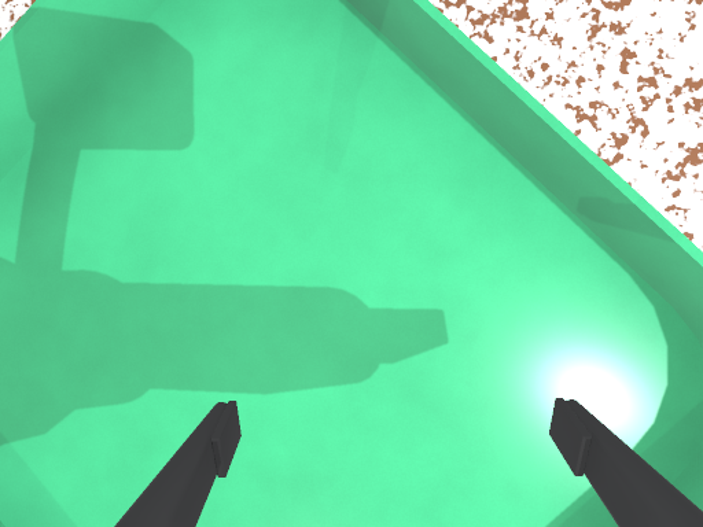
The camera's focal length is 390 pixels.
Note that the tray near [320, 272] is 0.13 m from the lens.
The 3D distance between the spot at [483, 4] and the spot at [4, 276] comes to 0.19 m.
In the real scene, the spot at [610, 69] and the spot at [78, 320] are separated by 0.2 m, point to point.
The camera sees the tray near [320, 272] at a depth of 0.13 m.
